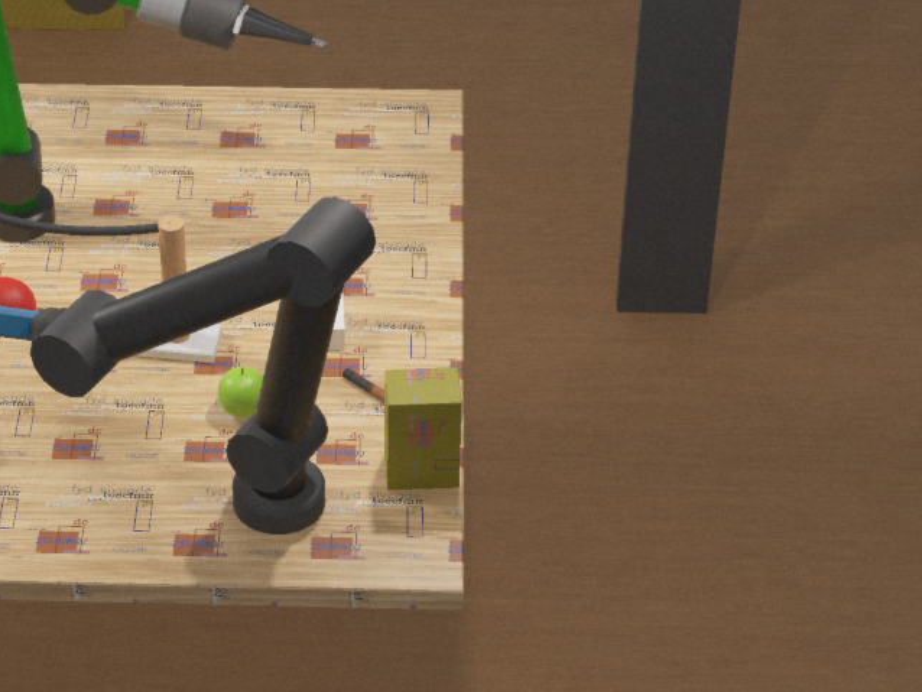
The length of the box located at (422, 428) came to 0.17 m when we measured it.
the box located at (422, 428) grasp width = 0.1 m
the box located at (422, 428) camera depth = 3.6 m
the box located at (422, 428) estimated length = 0.17 m
